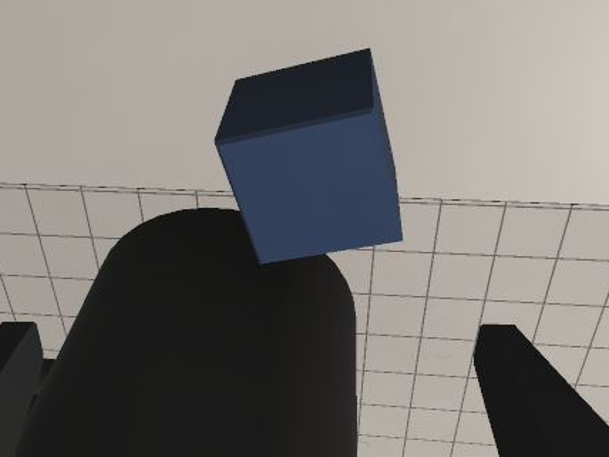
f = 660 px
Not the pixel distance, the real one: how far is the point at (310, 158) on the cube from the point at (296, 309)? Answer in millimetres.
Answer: 43 mm
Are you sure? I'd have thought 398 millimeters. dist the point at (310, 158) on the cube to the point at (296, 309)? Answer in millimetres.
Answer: 43 mm
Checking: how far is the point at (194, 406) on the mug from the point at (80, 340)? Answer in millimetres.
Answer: 40 mm
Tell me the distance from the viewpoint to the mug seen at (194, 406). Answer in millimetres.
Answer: 125 mm
